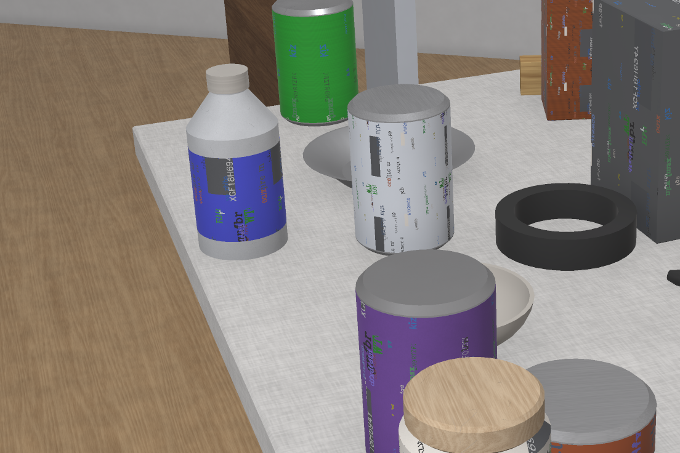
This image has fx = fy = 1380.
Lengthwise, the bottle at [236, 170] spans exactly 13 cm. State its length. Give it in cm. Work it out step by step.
Real size = 13.0 cm (from the question)
No estimate is needed, so the answer is 13.0 cm.
